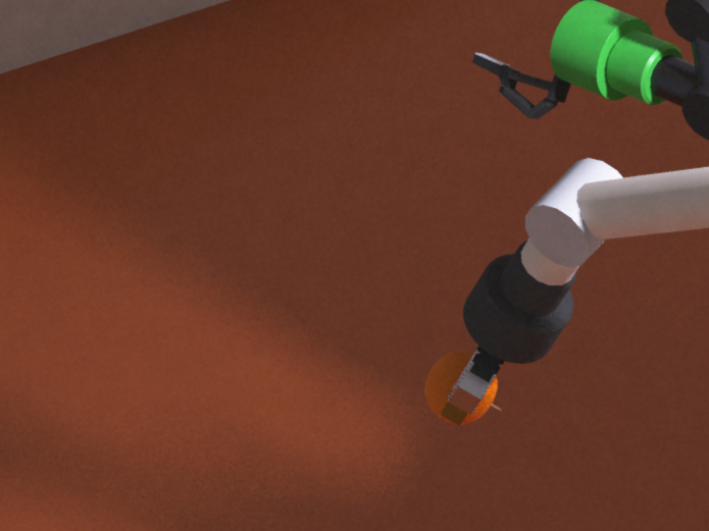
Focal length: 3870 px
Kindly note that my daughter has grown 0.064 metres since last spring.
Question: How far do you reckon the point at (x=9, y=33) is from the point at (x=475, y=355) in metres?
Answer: 2.6 metres.

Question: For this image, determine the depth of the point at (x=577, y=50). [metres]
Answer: 3.5 metres.

